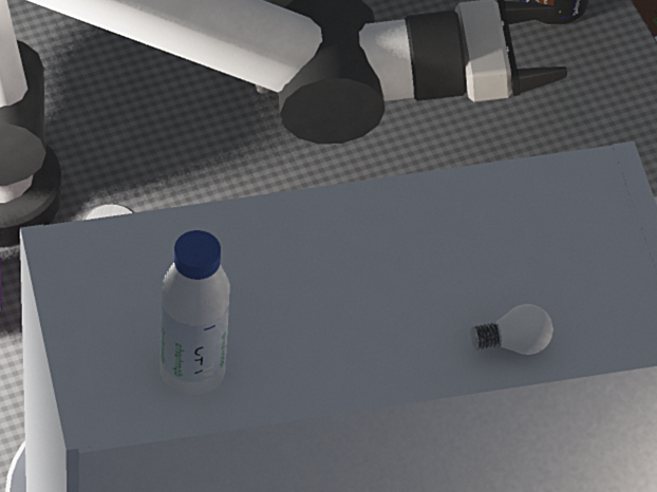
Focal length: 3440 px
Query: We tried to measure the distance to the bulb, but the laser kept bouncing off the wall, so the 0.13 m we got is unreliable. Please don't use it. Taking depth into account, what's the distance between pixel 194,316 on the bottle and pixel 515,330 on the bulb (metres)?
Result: 0.23 m
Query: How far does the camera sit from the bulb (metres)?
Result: 2.3 m
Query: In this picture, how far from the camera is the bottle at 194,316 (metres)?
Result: 2.23 m
